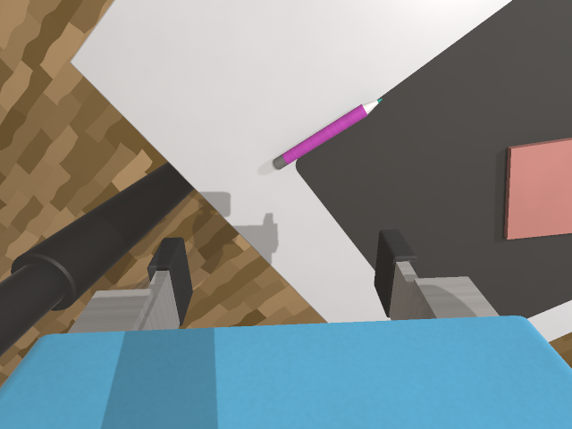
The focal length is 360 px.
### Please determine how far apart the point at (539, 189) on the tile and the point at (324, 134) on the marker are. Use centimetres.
21.5

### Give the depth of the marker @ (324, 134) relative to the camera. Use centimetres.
35

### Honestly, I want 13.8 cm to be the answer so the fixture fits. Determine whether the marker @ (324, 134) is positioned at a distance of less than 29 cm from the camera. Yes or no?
No.

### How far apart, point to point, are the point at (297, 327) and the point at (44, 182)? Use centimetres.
159.7

